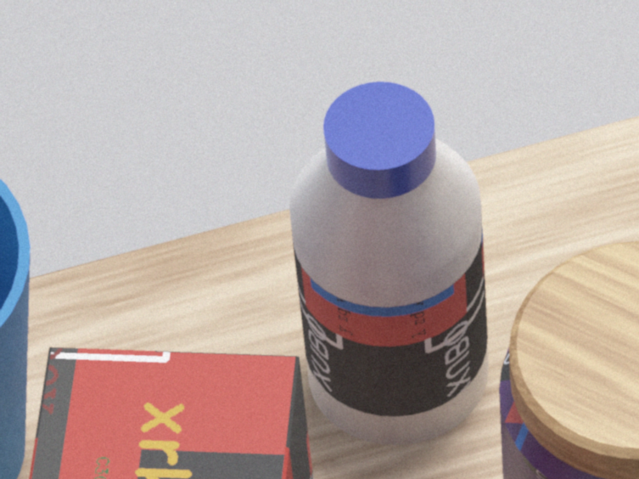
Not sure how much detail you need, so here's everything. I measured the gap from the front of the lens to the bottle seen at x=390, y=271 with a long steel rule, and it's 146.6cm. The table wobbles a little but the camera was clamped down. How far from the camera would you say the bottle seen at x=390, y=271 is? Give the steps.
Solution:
Depth ≈ 146.6 cm, as given
Answer: 146.6 cm
